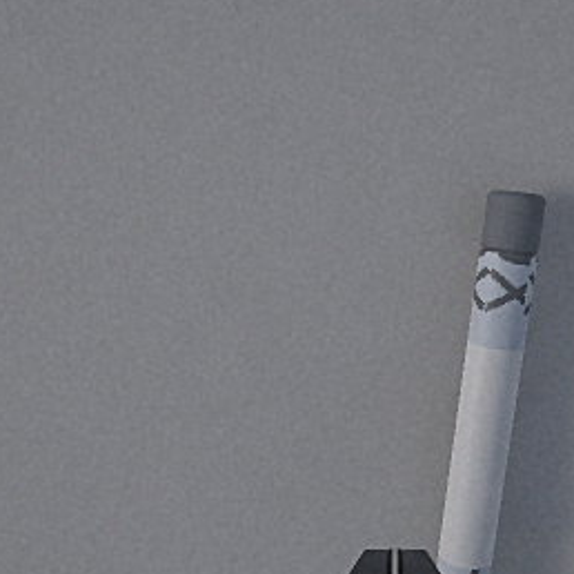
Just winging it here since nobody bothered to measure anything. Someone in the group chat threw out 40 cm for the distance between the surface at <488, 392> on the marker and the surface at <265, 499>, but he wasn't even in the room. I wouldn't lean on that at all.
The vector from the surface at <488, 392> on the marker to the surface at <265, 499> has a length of 5.9 cm.
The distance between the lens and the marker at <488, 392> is 15.4 cm.
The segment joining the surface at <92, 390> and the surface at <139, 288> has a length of 2.6 cm.
